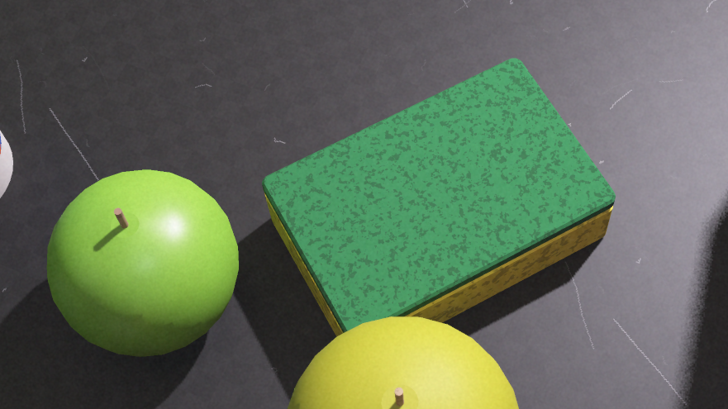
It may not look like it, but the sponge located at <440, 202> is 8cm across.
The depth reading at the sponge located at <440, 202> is 47cm.
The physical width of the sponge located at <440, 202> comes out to 8cm.
